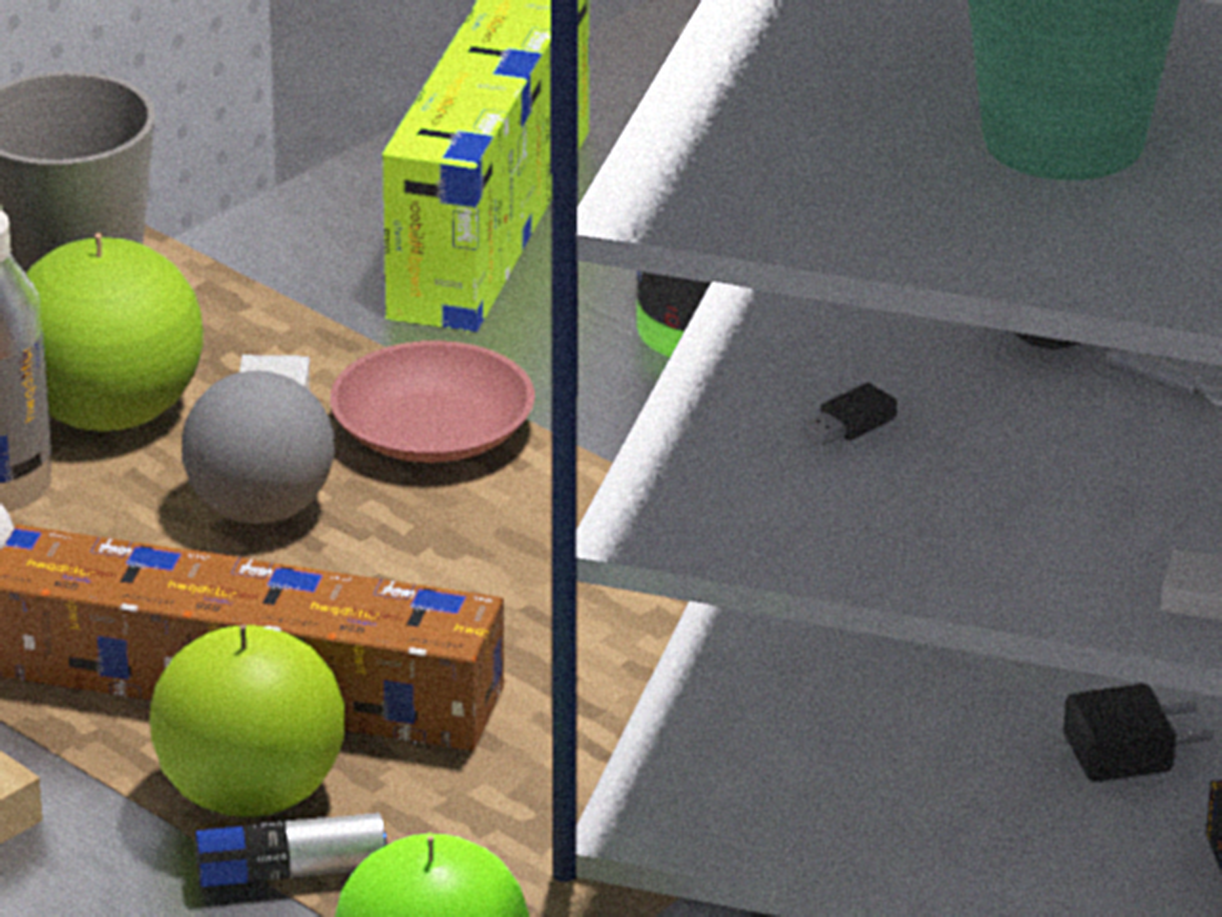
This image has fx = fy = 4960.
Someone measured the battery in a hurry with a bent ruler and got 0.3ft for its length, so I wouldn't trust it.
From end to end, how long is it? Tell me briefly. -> Around 0.2ft, longest side.
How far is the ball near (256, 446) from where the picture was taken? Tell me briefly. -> Estimated at 6.7ft.
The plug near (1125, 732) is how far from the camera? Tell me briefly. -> 6.2ft or so.
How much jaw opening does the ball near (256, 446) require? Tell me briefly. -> Looks like 0.2ft.
